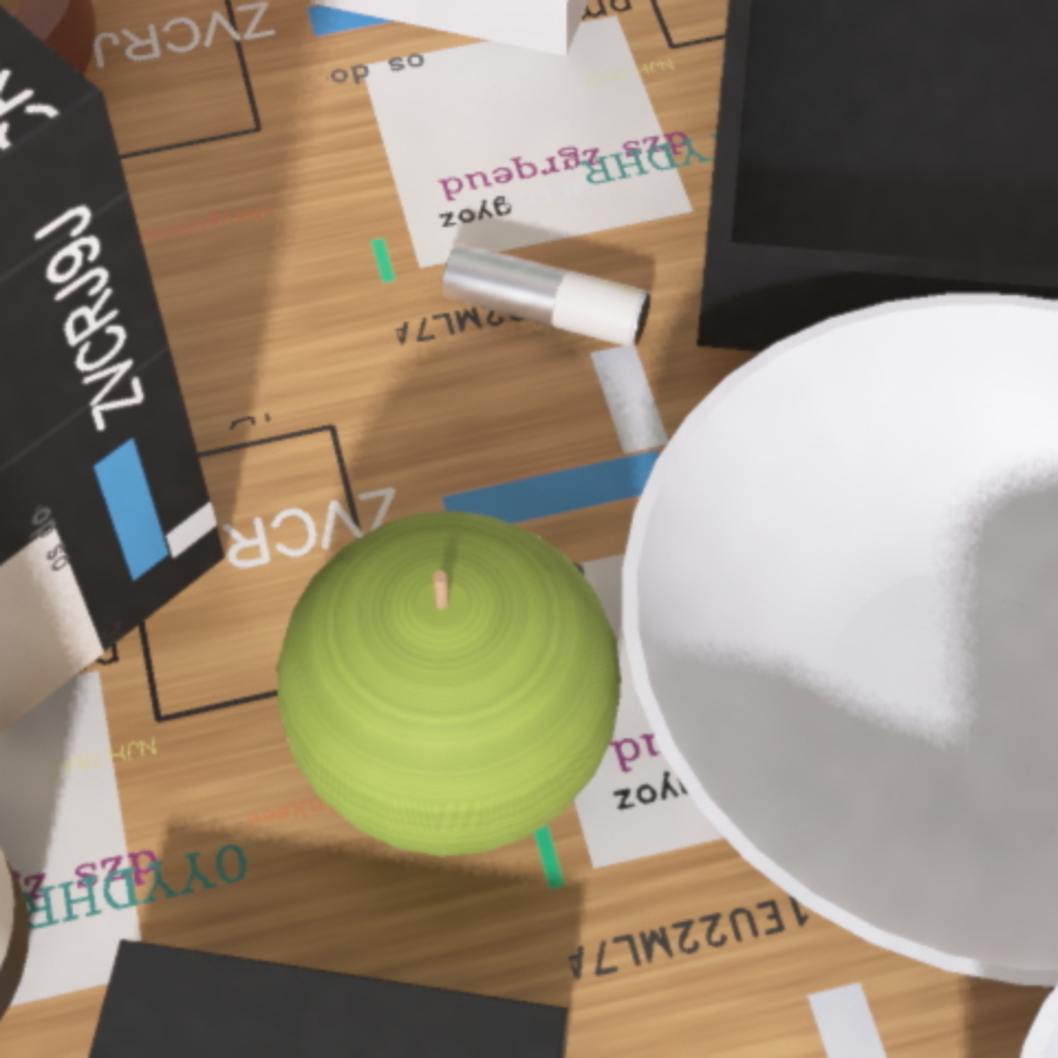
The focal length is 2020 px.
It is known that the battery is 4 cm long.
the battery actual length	4 cm
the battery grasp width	1 cm
